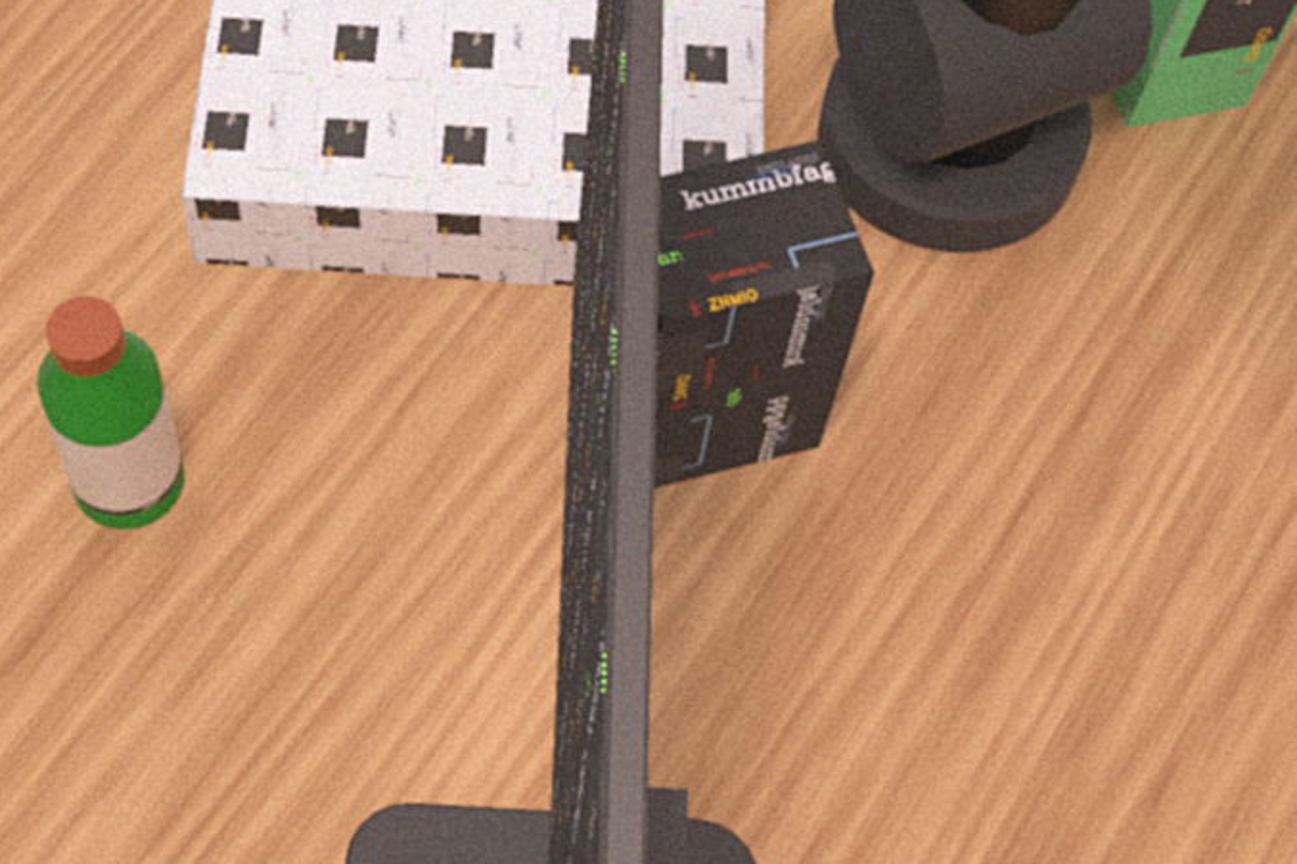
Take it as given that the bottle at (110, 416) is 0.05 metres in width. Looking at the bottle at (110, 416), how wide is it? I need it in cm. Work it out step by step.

True span ~ 5.0 cm (as stated)
Answer: 5.0 cm
